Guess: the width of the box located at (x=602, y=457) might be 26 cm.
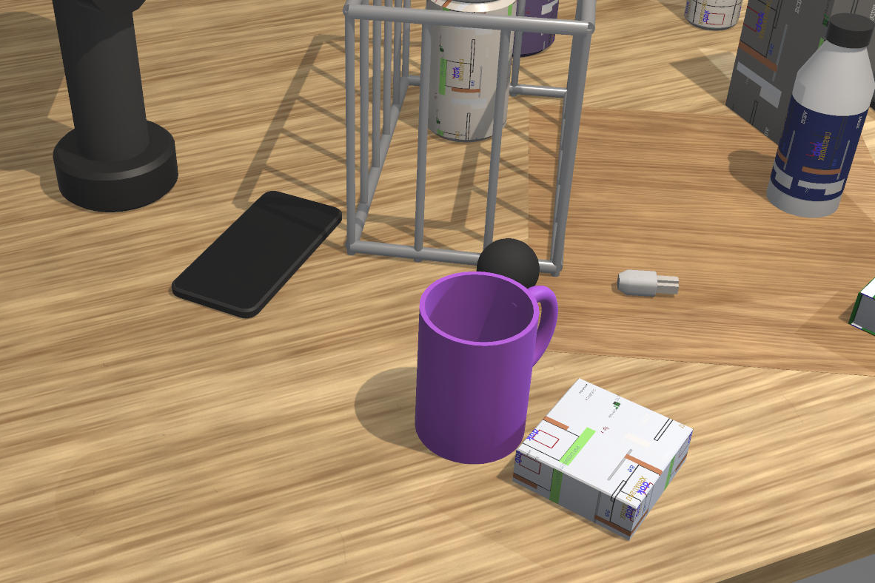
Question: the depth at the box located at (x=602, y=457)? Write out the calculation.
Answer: Physical size ≈ 7.7 cm
Endpoints: (540, 423), (666, 487)
Size in the image = sqrt((666 - 540)^2 + (487 - 423)^2) = 141 px
Focal length ≈ 1130 px
Depth = focal length * physical size / size in the image = 1130 * 7.7 / 141 = 61.7 cm
